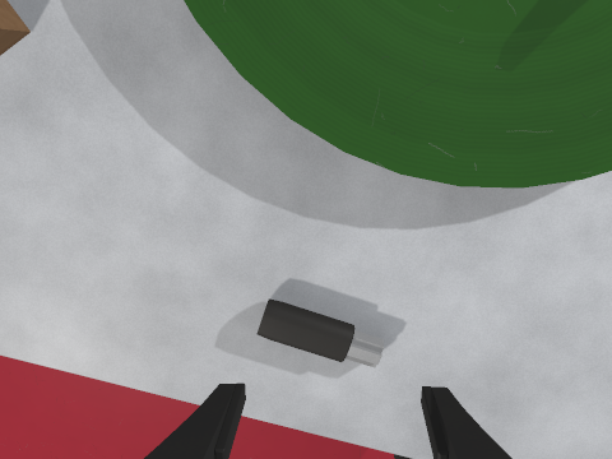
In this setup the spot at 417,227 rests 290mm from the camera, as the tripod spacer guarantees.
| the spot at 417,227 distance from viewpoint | 290mm |
